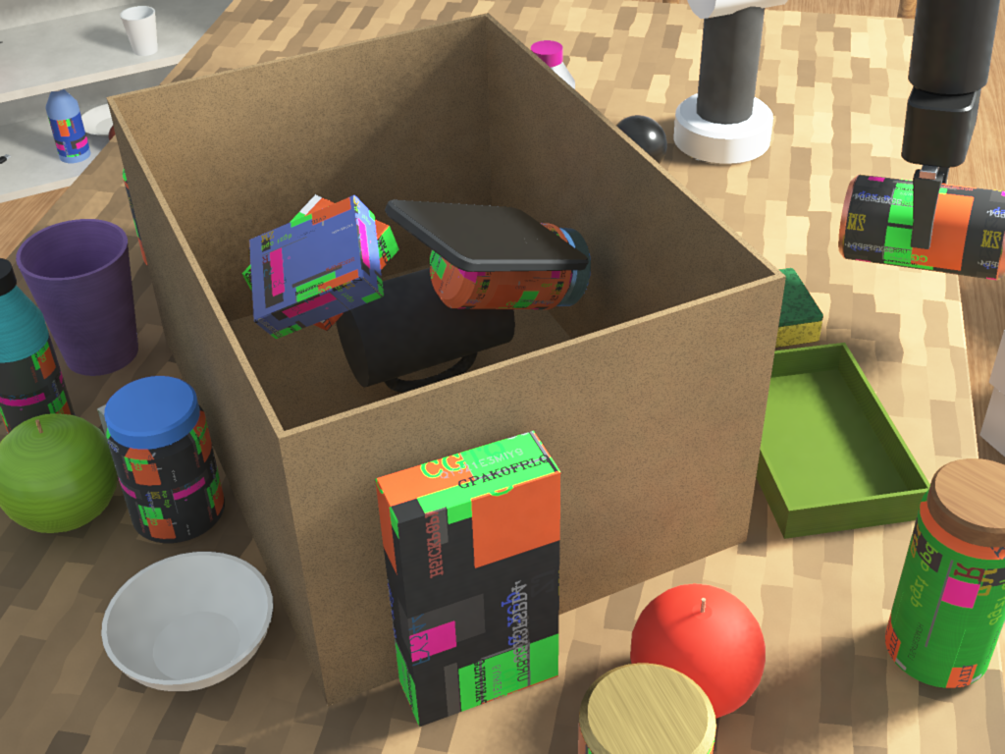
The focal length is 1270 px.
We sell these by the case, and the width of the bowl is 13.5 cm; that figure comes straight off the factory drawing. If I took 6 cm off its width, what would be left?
7.5 cm.
